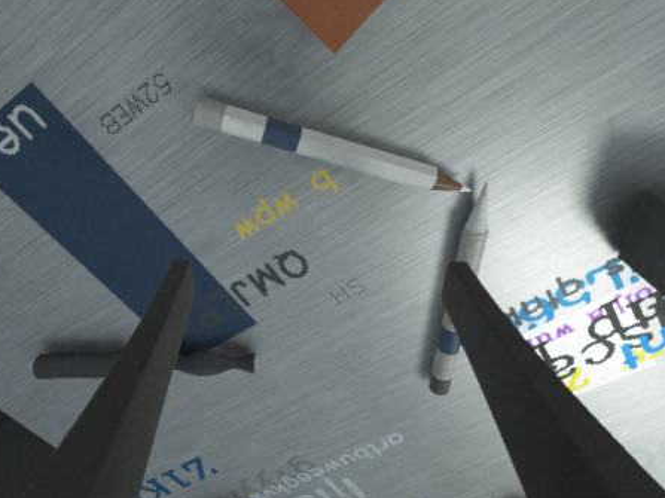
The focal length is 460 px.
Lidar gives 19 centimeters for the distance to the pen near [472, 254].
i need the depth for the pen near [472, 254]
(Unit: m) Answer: 0.19m, as you mentioned.
